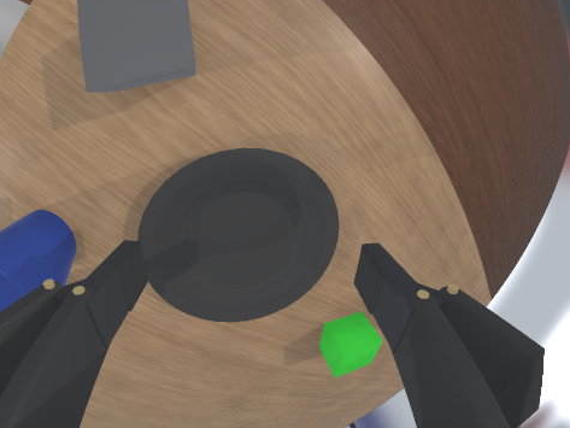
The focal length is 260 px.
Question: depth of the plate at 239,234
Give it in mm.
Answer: Approximately 197mm

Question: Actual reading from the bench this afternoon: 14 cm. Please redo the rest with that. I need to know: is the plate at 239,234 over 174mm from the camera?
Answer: No

